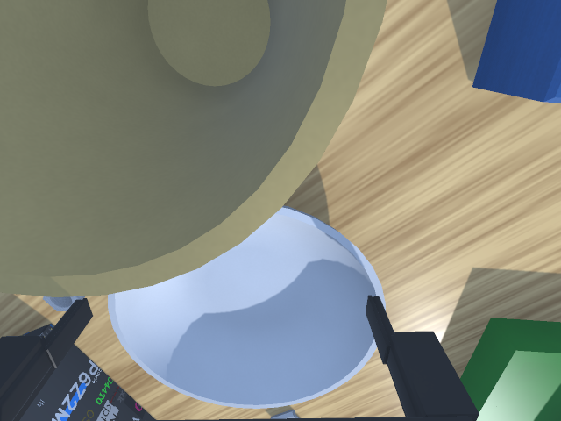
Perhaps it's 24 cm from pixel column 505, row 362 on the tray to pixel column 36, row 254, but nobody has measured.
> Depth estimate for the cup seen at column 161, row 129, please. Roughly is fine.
8 cm
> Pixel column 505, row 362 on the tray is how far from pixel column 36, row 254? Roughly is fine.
20 cm
